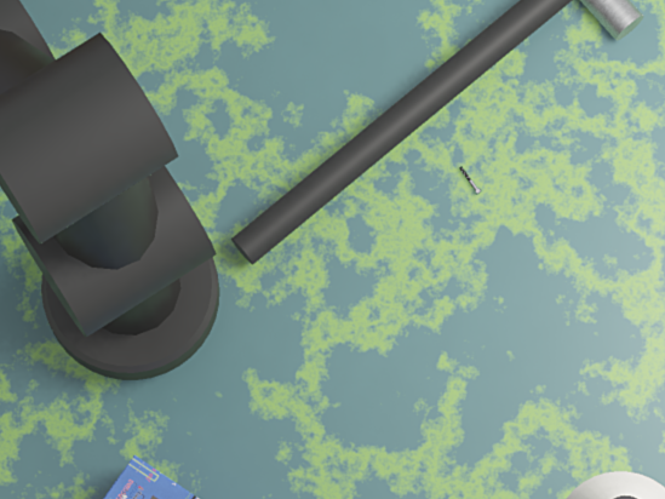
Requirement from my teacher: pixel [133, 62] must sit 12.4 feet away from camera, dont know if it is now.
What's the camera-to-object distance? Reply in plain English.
About 10.3 feet.

